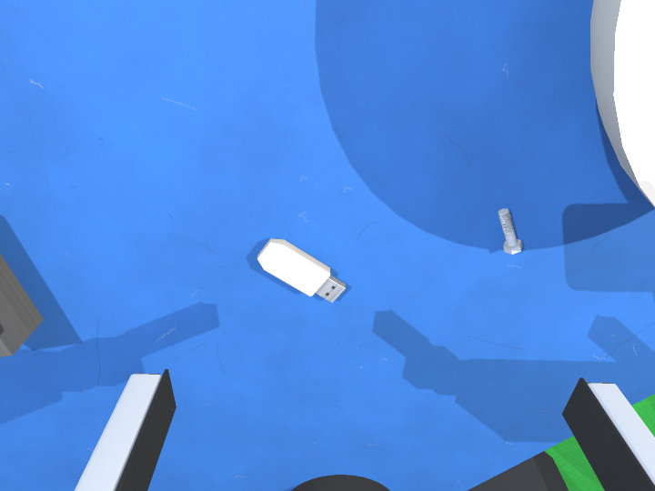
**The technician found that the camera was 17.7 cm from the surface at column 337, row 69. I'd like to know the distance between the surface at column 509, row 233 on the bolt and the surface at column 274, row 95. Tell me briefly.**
Straight line: 12.9 cm.

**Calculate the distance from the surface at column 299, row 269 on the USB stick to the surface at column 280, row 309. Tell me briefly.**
It comes to 3.5 cm.

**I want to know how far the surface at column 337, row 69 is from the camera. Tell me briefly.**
According to the information above, 17.7 cm.

